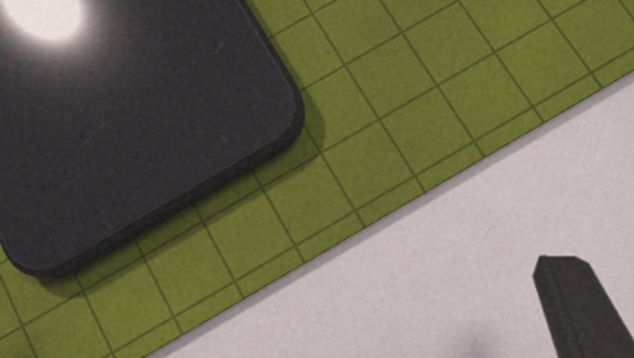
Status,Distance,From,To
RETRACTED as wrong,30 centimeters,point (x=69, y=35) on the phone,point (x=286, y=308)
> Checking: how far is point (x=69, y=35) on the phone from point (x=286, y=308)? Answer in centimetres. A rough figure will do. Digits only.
8
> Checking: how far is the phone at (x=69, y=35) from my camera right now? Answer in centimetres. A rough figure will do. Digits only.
15
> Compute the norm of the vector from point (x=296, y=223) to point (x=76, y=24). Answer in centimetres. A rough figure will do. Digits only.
7
